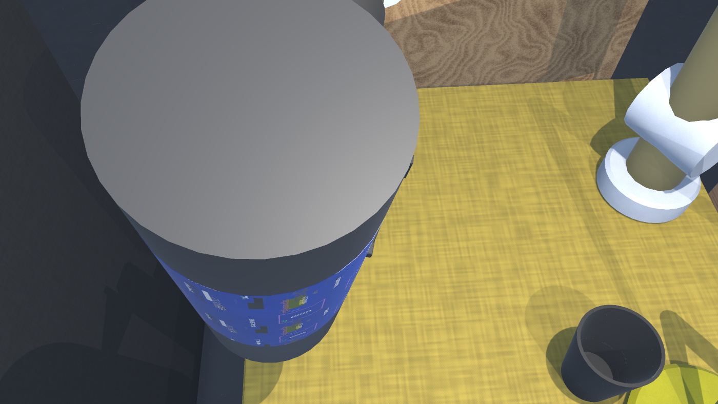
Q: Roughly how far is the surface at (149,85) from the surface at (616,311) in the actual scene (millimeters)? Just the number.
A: 451
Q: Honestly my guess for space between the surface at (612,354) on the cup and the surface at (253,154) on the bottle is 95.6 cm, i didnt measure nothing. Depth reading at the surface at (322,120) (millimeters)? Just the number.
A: 147
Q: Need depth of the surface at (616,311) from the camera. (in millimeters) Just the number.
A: 478
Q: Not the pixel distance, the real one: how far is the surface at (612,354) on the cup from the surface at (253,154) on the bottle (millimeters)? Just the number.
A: 482
